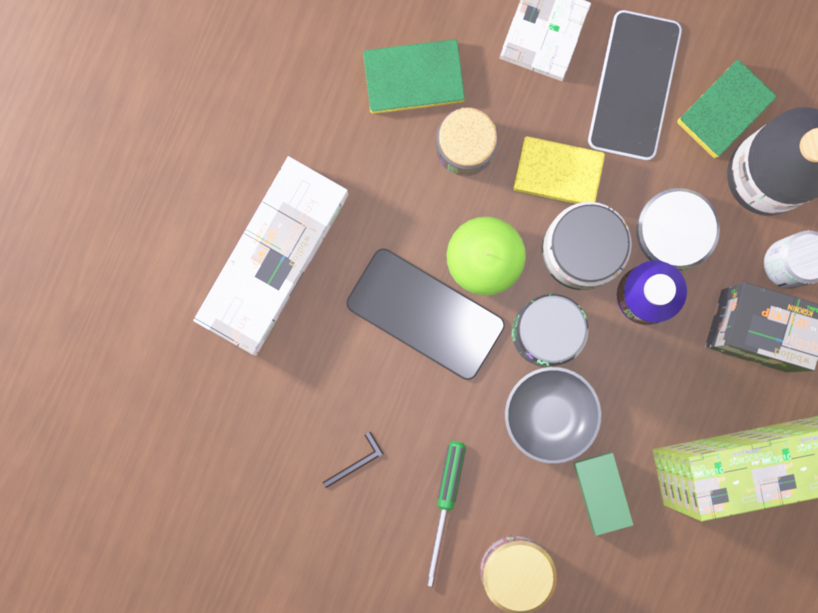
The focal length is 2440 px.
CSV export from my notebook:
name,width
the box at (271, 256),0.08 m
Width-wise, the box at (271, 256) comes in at 0.08 m.
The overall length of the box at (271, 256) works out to 0.21 m.
